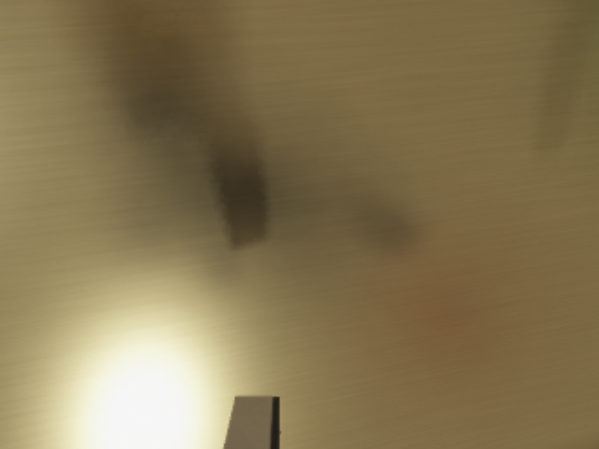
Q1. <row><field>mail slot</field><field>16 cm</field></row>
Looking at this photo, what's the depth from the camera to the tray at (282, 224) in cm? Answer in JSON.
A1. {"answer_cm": 12.1}

